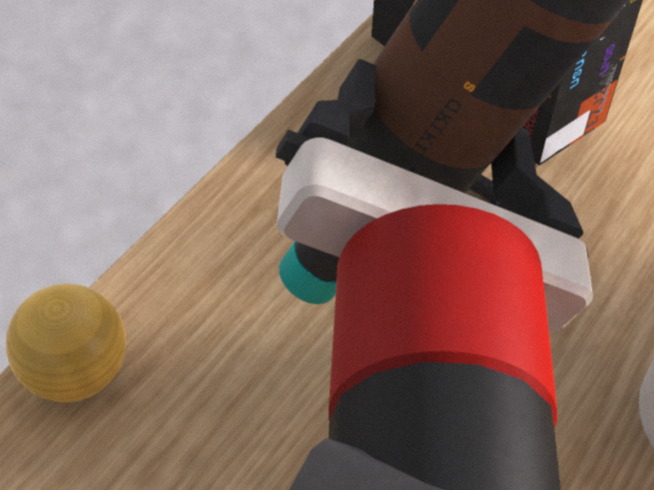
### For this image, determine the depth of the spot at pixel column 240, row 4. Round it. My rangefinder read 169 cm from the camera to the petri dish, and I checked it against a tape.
191 cm

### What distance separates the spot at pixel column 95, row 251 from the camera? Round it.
156 cm

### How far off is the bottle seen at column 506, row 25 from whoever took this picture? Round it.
36 cm

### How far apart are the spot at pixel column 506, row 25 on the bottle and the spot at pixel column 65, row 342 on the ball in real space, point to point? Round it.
25 cm

